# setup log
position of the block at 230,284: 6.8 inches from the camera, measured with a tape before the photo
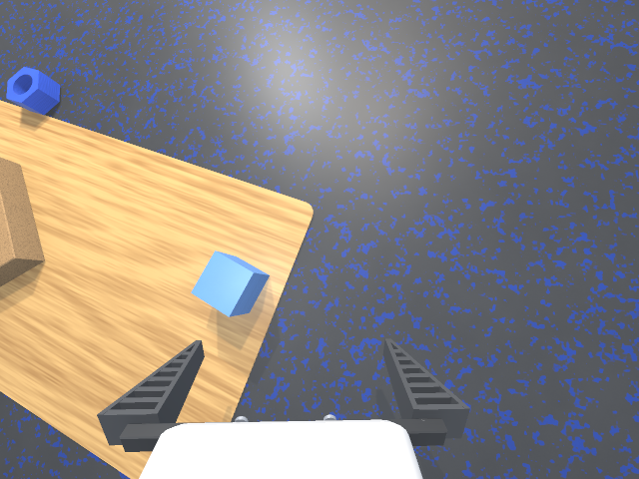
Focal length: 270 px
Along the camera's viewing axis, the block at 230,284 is 6.8 inches out.
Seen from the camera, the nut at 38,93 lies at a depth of 10 inches.
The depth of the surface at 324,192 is 8.2 inches.
